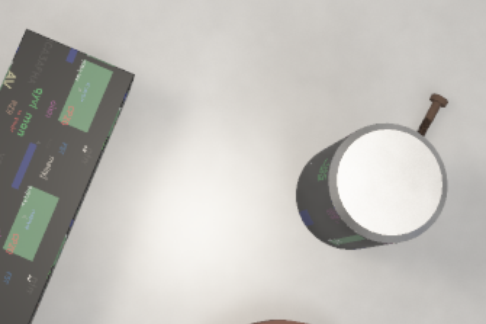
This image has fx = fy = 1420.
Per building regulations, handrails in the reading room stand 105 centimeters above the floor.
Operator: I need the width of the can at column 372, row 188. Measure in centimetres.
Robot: 6
